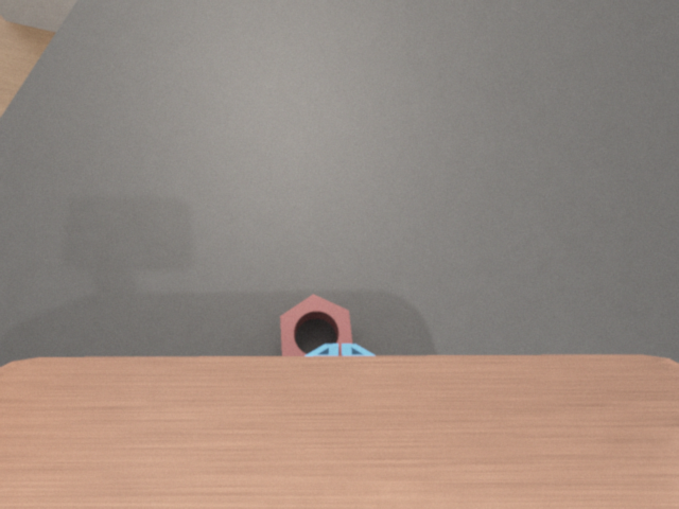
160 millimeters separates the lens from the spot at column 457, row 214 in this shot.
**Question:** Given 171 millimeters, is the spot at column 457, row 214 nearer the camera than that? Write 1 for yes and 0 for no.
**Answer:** 1

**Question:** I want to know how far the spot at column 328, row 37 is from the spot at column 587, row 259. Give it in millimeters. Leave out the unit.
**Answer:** 147

